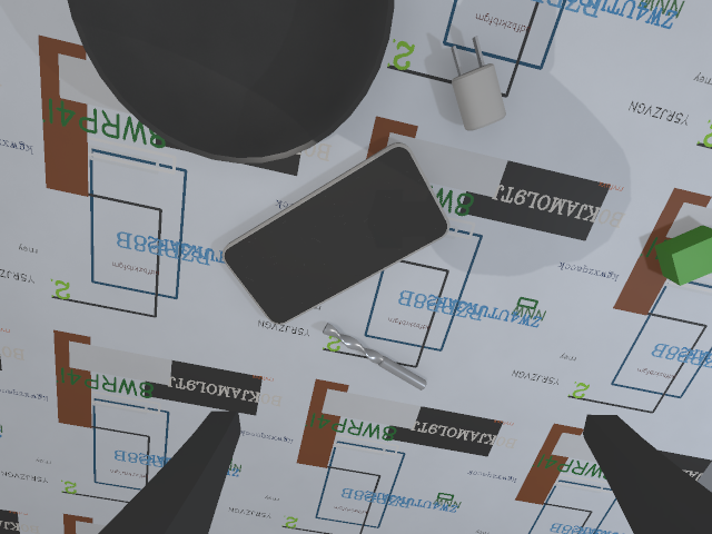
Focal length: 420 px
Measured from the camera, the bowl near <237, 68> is 24.9 centimeters away.
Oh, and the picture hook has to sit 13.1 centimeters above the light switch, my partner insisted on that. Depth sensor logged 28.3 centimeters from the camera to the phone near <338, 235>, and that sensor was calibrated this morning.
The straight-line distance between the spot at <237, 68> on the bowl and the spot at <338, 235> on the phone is 11.8 centimeters.
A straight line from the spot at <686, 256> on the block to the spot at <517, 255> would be 10.6 centimeters long.
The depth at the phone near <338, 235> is 28.3 centimeters.
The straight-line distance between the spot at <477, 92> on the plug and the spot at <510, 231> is 9.8 centimeters.
